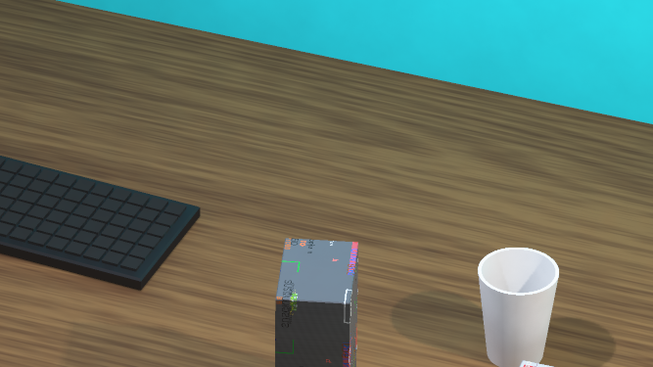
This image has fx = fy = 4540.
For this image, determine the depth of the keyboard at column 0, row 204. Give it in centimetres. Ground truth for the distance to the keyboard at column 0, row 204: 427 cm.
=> 427
